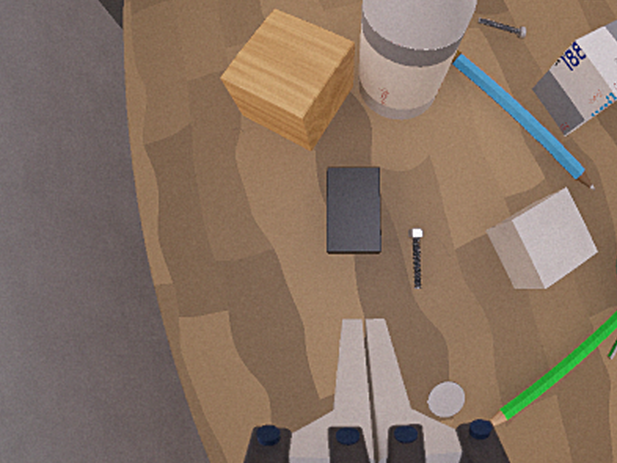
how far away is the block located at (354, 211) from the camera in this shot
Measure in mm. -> about 201 mm
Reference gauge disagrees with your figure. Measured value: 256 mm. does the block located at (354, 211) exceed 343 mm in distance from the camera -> no
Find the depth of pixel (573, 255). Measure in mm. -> about 211 mm
